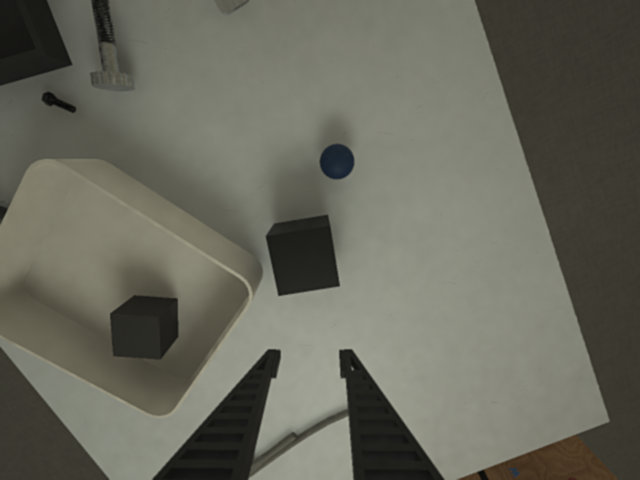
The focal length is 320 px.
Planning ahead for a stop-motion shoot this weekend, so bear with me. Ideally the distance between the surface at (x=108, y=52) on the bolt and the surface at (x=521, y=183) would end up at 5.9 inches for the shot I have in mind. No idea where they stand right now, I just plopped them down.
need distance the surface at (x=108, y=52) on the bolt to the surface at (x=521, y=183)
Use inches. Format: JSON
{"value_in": 13.9}
